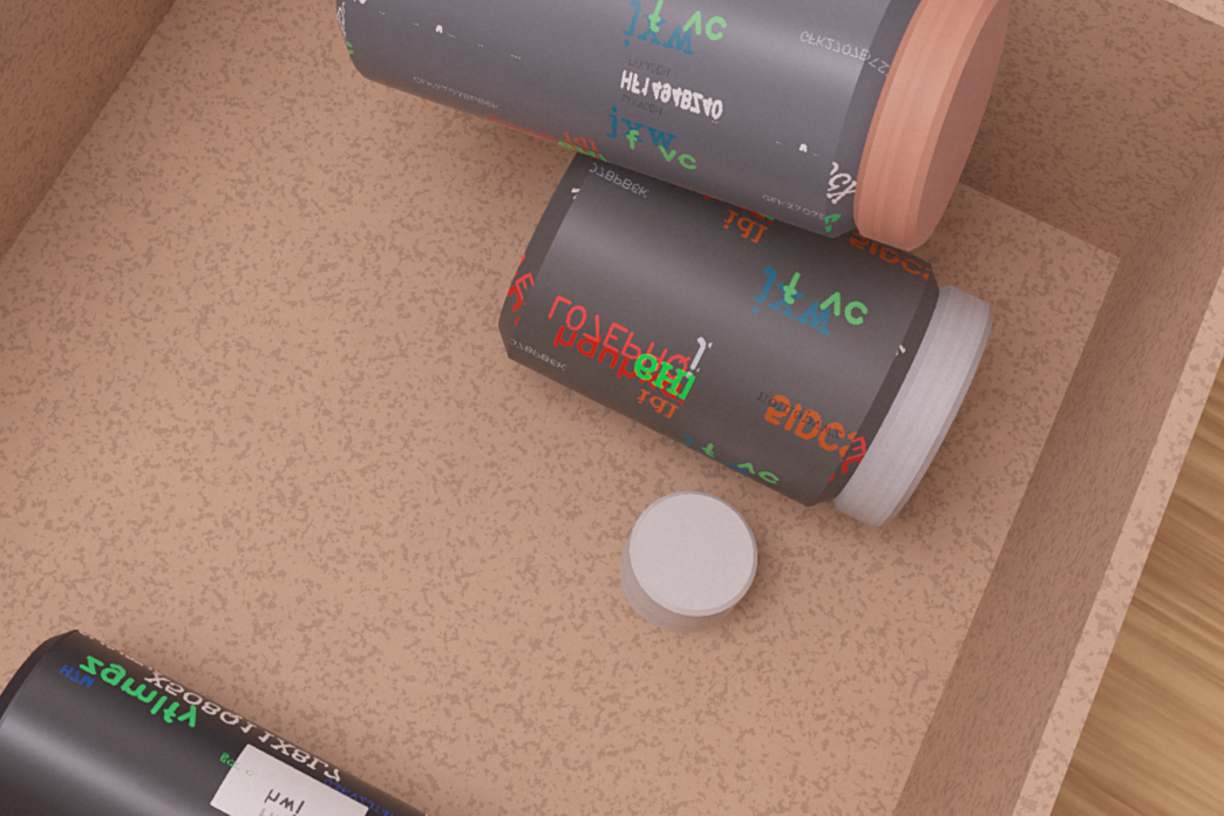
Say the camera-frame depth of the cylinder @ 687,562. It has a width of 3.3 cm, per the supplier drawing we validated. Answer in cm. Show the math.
Actual span = 3.3 cm (as stated)
Edges: (634, 526), (741, 597)
Span in the image = √((741 − 634)² + (597 − 526)²) = 128 px
Focal length ≈ 1960 px
Distance = focal length × actual span / span in the image = 1960 × 3.3 / 128 = 50.5 cm
